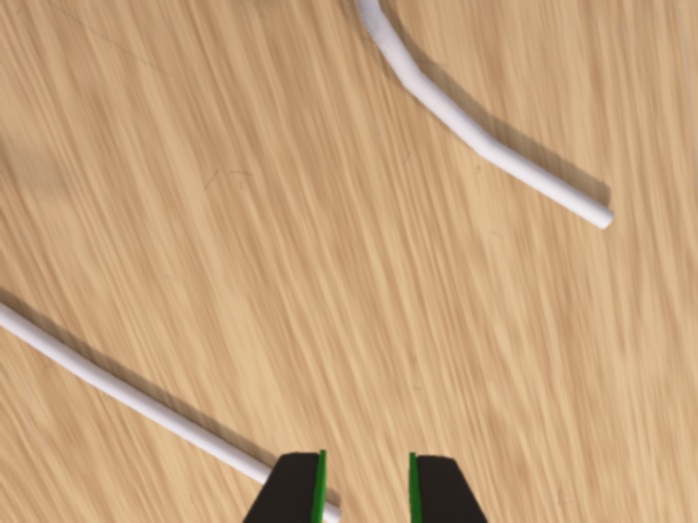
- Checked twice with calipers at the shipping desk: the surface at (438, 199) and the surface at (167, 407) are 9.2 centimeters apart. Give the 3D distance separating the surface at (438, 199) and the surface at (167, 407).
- 9.2 centimeters.
